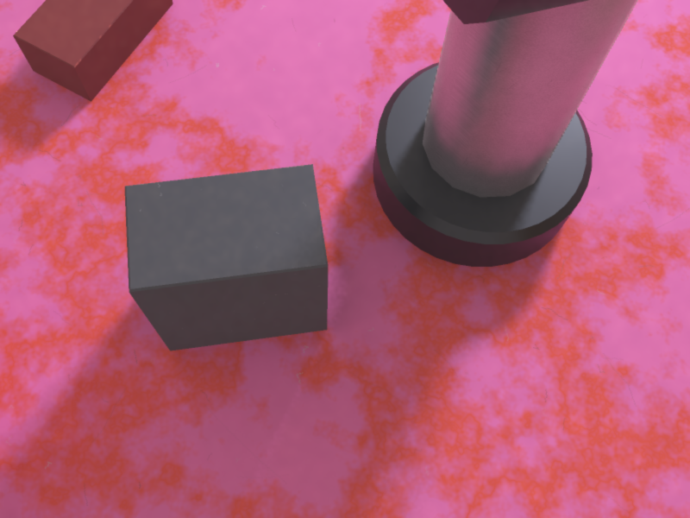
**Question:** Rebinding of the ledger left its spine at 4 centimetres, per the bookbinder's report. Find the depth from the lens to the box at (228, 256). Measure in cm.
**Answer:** 27.3 cm

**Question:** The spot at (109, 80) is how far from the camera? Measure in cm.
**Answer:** 39.5 cm

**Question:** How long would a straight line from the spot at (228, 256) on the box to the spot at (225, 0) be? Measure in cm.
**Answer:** 20.5 cm

